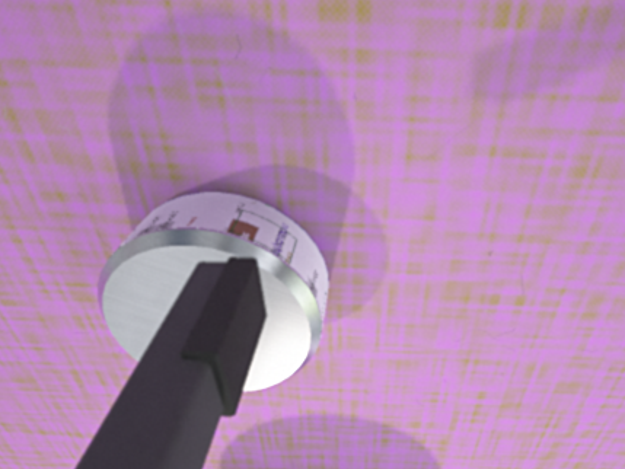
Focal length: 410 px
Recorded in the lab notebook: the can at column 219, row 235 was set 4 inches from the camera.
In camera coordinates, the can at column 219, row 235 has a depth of 4 inches.
